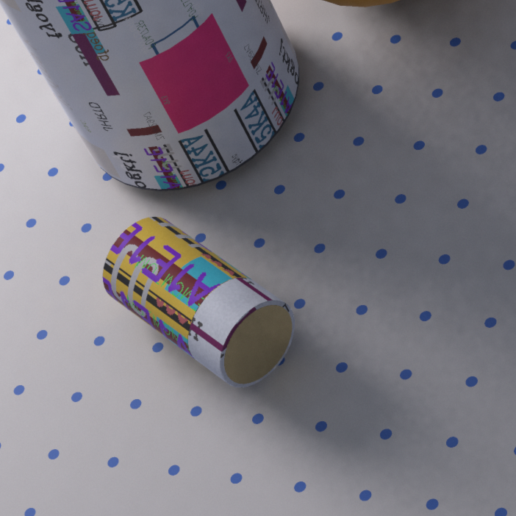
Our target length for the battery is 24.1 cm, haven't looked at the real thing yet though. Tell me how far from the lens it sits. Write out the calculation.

True span ≈ 5.5 cm
Edge pixels: (117, 240), (280, 361)
Span in the image = √((280 - 117)² + (361 - 240)²) = 203 px
Focal length ≈ 2640 px
Distance = focal length × true span / span in the image = 2640 × 5.5 / 203 = 71.5 cm
